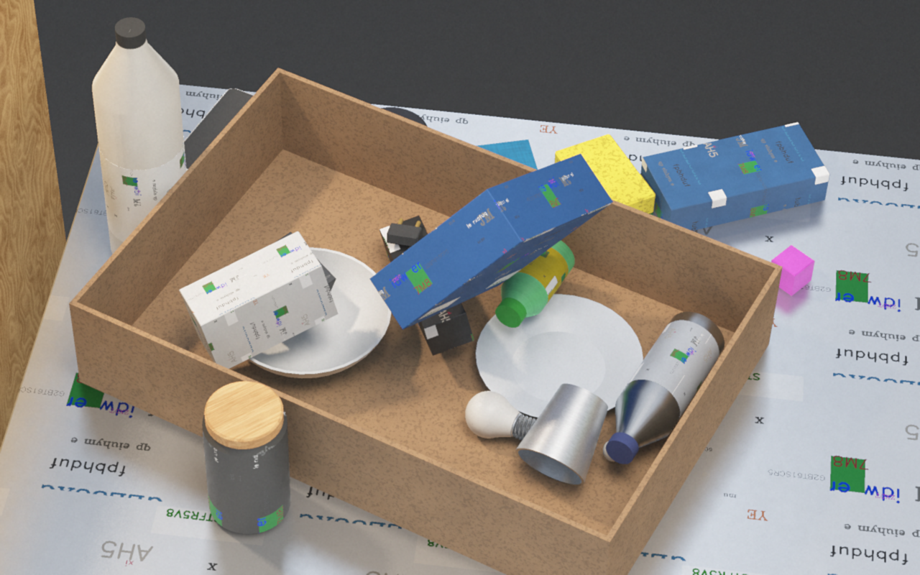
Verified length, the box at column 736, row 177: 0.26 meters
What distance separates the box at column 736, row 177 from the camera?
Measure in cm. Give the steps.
True size ~ 26.0 cm (from the question)
Edges: (655, 196), (820, 159)
Apparent size = sqrt((820 - 655)**2 + (196 - 159)**2) = 169 px
Focal length ~ 2480 px
Depth = focal length * true size / apparent size = 2480 * 26.0 / 169 = 381.5 cm
